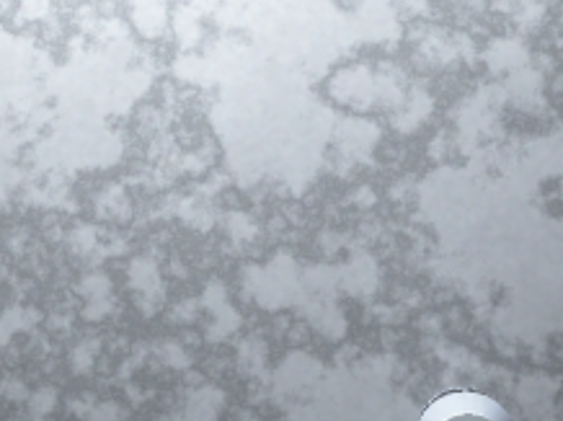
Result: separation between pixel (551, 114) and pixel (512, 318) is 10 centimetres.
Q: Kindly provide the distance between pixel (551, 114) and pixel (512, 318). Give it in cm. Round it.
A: 10 centimetres
